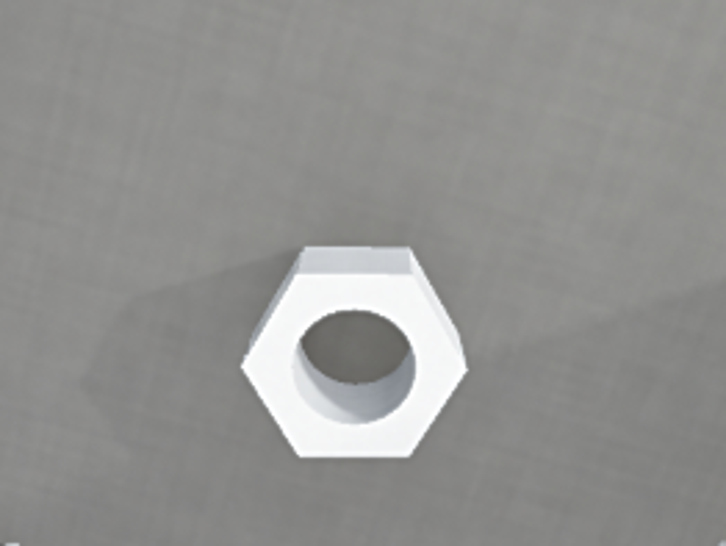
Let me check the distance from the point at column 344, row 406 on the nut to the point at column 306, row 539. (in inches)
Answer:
about 1.4 inches
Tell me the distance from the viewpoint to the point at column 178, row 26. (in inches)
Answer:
about 6.4 inches
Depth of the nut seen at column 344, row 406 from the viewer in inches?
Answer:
about 6.8 inches
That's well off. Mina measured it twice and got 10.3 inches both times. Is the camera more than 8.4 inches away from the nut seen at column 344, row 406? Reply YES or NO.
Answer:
YES
